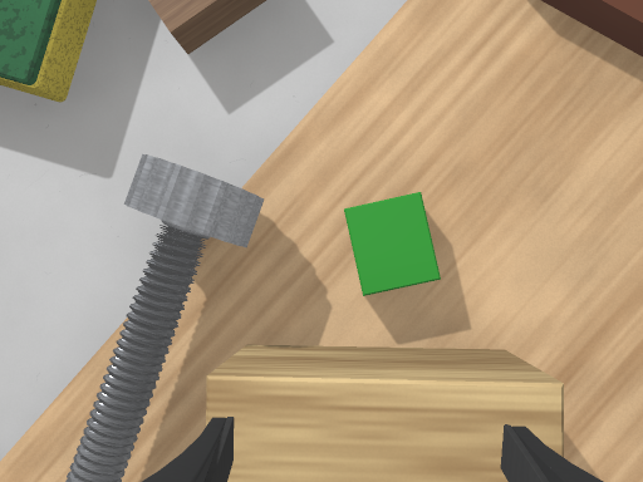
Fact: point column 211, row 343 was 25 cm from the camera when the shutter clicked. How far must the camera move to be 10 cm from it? It works out to 15 cm.
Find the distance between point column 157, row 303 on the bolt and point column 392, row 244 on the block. It comes to 9.1 cm.
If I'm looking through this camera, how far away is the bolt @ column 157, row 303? 22 cm from the camera.
